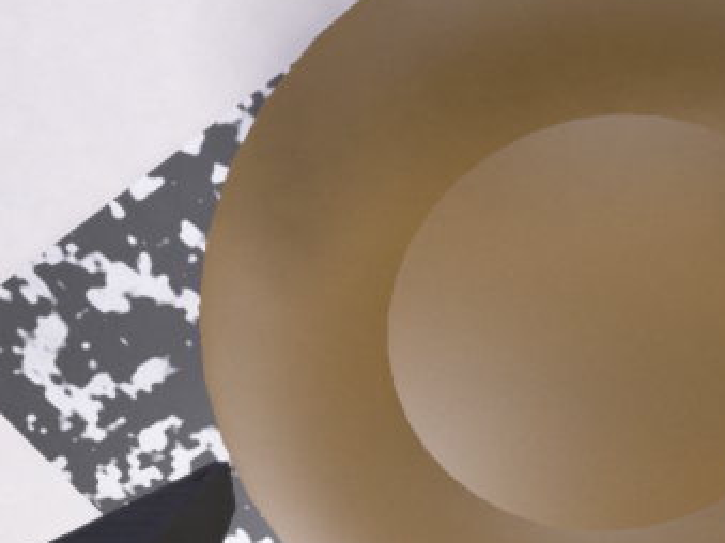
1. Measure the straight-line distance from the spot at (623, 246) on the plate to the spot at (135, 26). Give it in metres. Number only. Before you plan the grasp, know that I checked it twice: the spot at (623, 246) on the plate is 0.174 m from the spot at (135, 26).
0.174
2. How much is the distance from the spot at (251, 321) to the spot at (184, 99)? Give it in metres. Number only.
0.076
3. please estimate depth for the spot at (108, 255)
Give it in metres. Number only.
0.26
